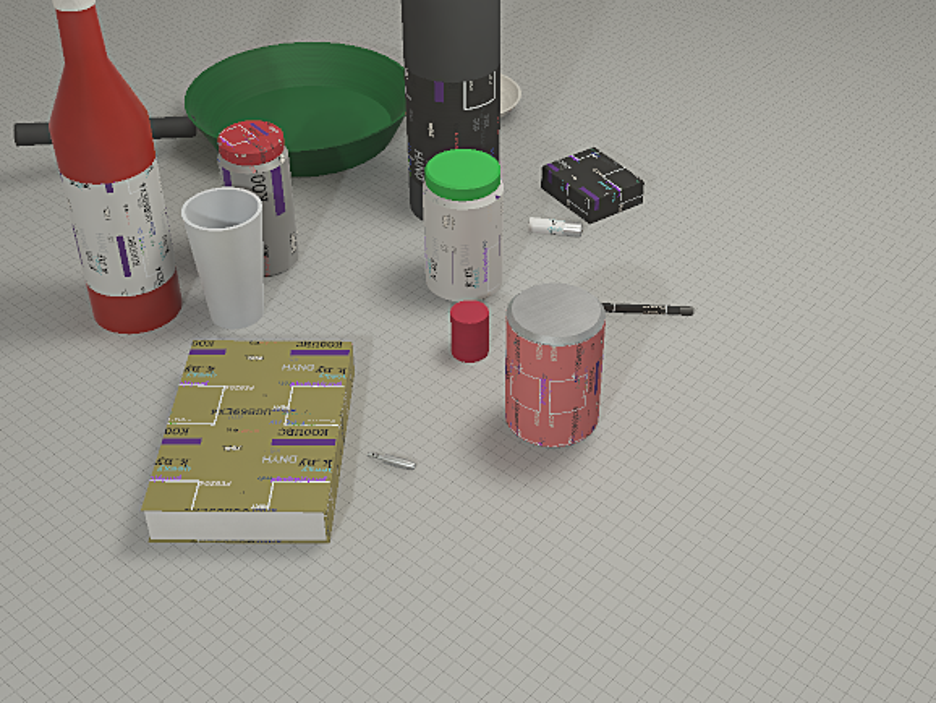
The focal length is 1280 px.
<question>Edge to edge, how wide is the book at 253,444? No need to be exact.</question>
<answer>It's about 0.13 m across.</answer>
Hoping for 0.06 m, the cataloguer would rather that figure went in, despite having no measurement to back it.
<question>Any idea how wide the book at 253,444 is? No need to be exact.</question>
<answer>Probably around 0.13 m.</answer>
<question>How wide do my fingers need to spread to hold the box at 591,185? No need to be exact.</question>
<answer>About 0.09 m.</answer>
